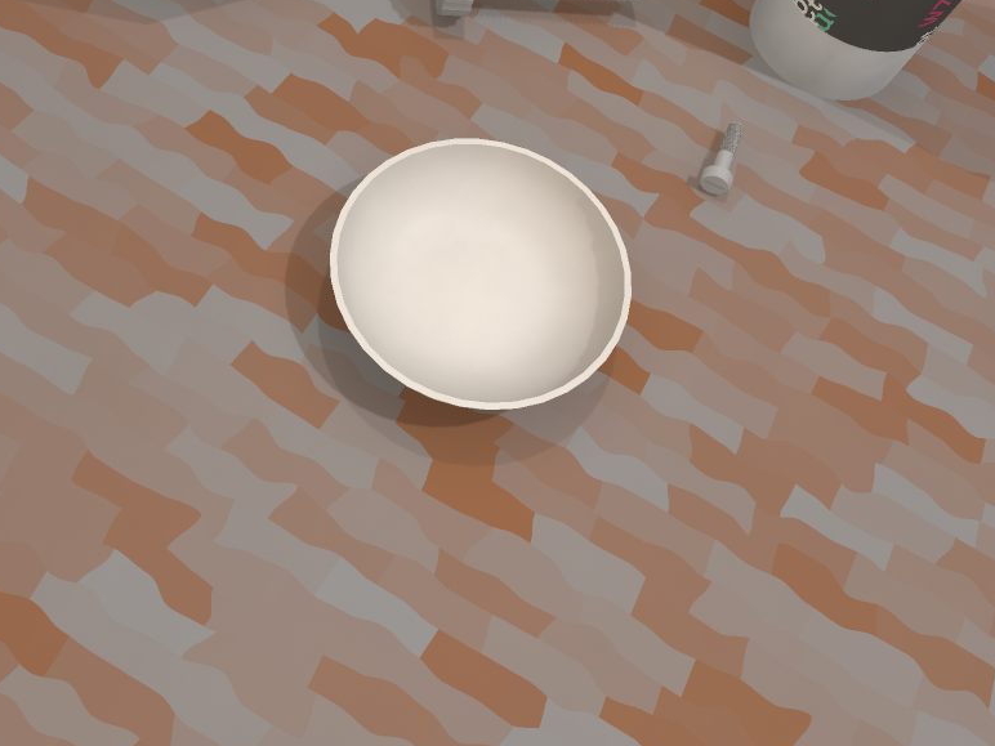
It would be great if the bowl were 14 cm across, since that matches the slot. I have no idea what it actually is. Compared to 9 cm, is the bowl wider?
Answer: yep
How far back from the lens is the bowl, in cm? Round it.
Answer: 43 cm
